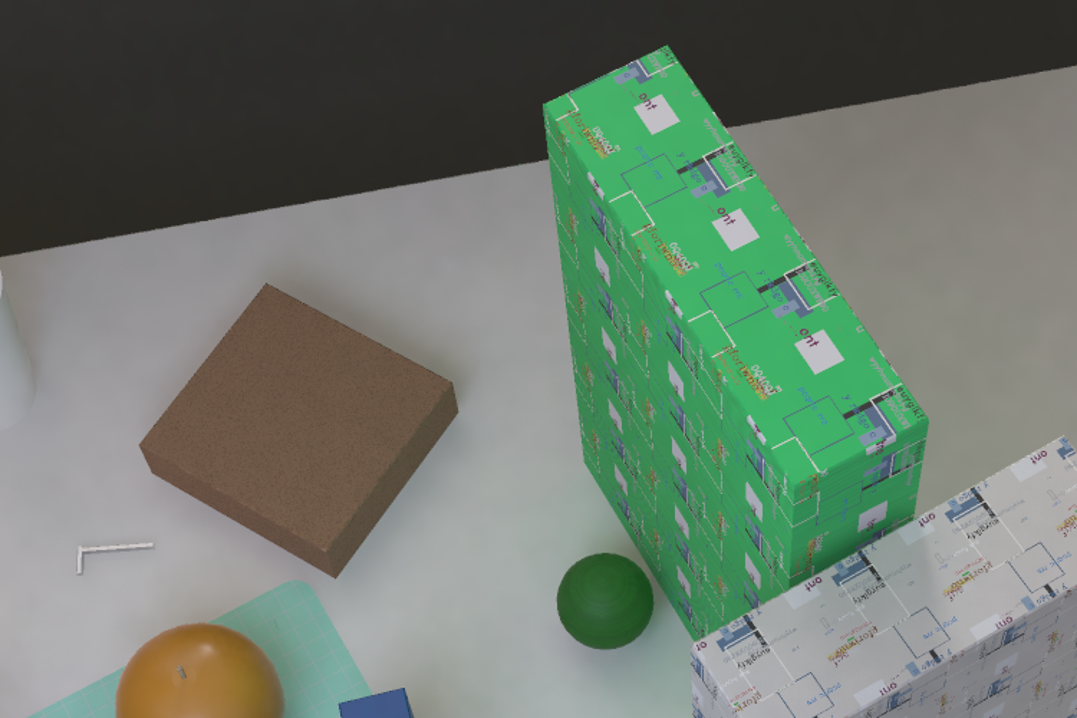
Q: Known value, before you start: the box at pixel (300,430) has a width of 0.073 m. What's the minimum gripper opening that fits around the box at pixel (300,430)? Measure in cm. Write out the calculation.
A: Physical size: about 7.3 cm (as stated)
No estimate is needed, so the answer is 7.3 cm.
